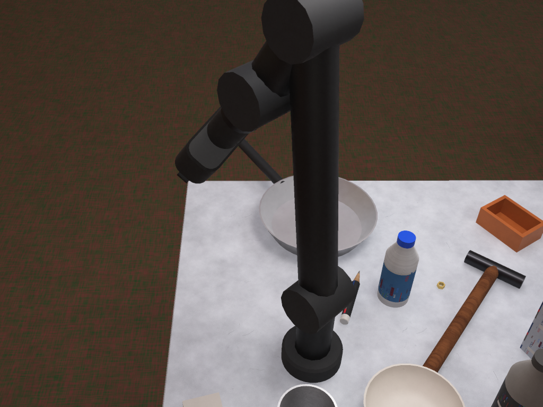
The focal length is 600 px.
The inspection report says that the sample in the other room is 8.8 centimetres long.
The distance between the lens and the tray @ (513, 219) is 126 centimetres.
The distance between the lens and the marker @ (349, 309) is 105.4 centimetres.
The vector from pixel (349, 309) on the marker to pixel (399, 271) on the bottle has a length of 11.3 centimetres.
